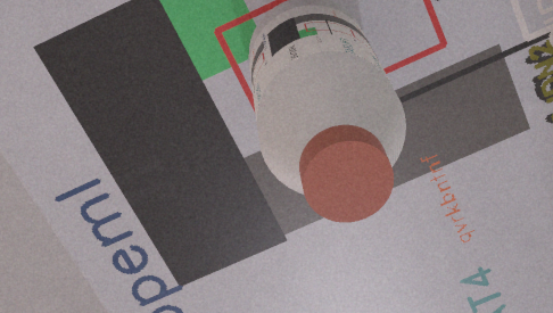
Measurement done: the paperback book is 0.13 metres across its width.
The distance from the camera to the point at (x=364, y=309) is 0.47 metres.
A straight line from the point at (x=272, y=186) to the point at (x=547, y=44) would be 0.15 metres long.
